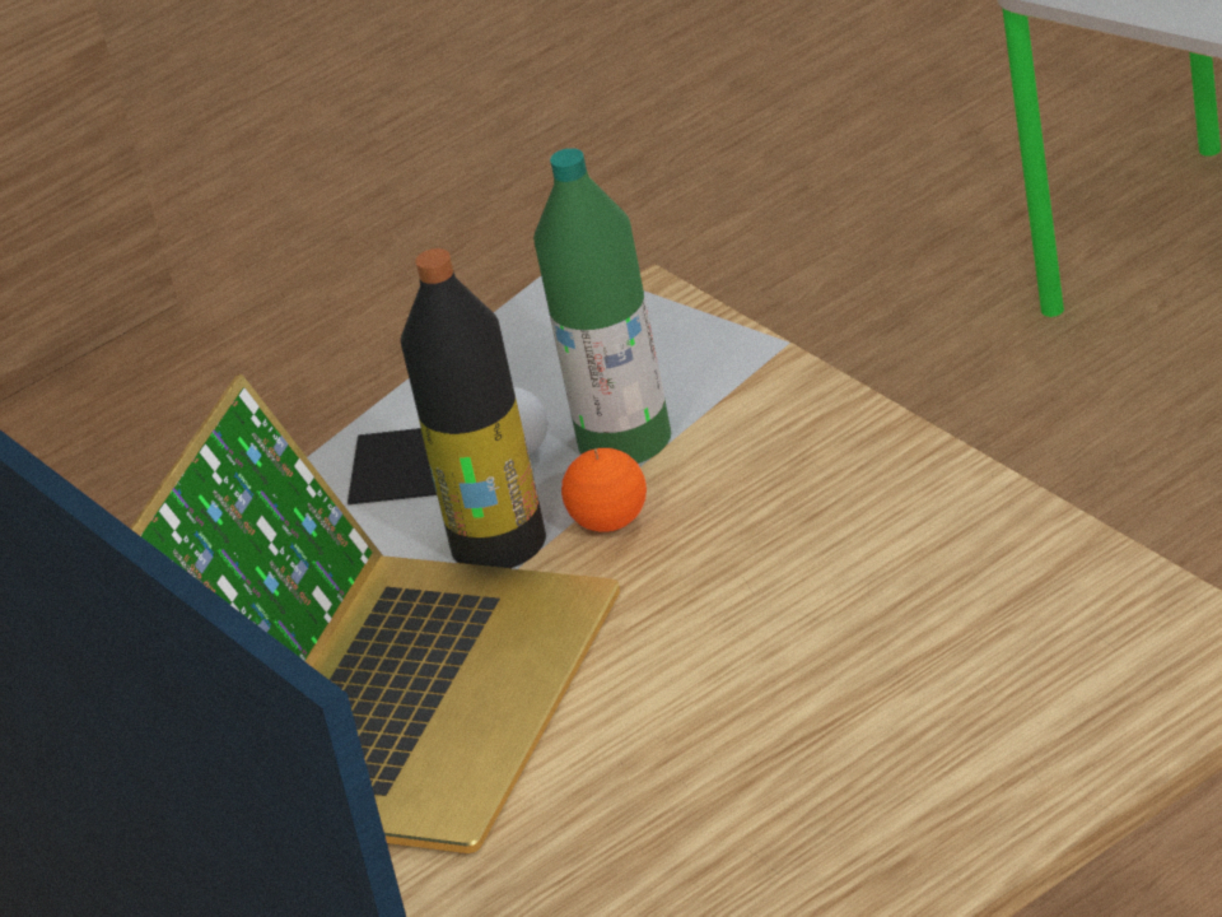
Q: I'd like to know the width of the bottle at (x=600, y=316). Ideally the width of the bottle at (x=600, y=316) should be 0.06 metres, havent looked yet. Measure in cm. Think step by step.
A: Depth ≈ 370.0 cm
Edge pixels: (550, 316), (645, 297)
Size in the image = √((645 − 550)² + (316 − 297)²) = 97 px
Focal length ≈ 4120 px
True size = depth × size in the image ÷ focal length = 370.0 × 97 ÷ 4120 = 8.7 cm
